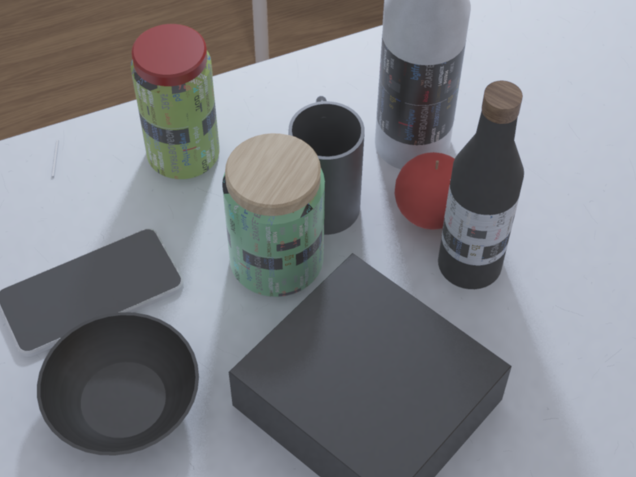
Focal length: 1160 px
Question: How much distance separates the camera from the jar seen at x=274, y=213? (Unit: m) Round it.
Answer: around 0.96 m

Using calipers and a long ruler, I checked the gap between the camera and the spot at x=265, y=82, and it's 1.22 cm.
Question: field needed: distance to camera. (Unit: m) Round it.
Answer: Roughly 1.22 m. The 1.22 cm figure must have the wrong number or unit.

